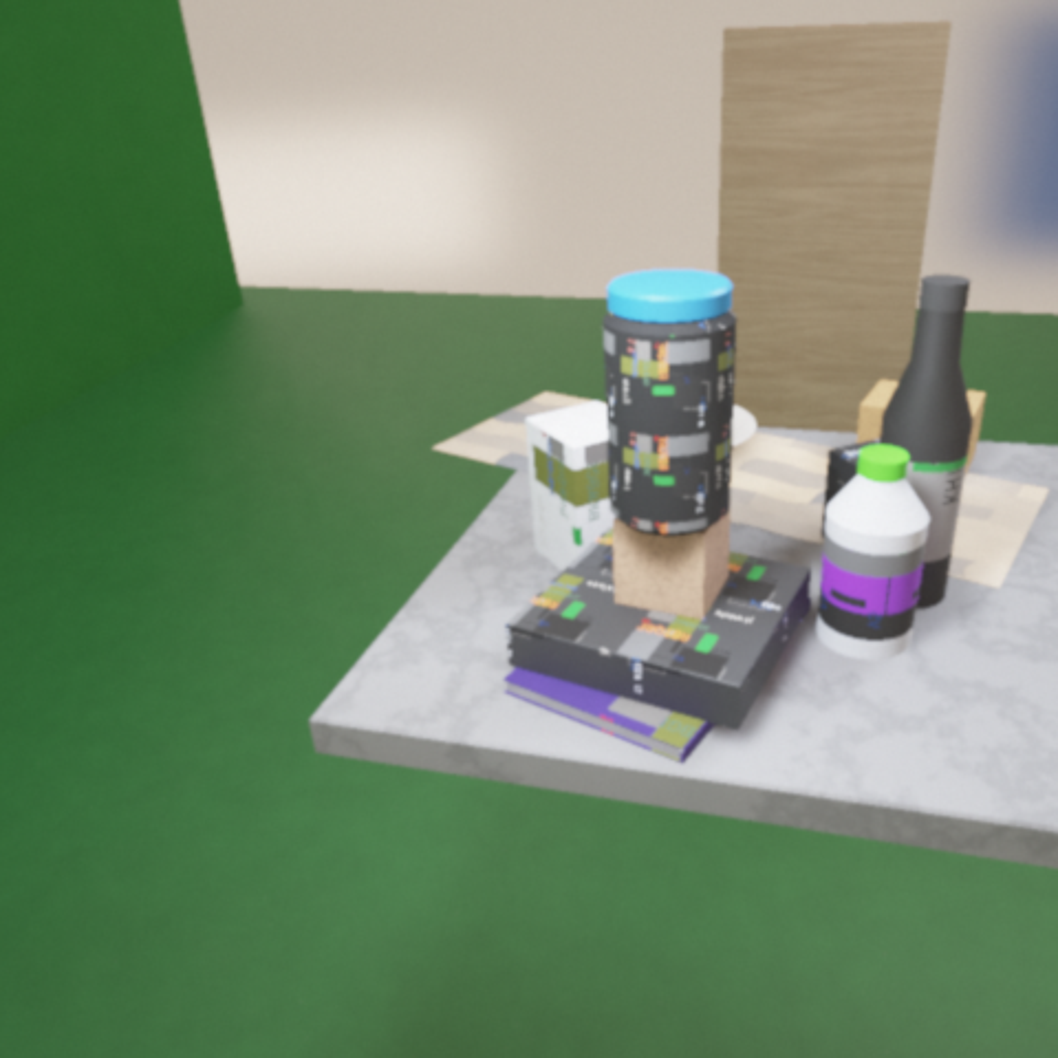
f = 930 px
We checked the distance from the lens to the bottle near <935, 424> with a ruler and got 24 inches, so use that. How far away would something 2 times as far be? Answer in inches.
48 inches
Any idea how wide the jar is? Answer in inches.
2.8 inches
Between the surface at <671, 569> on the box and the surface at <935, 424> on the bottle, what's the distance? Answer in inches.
7.9 inches
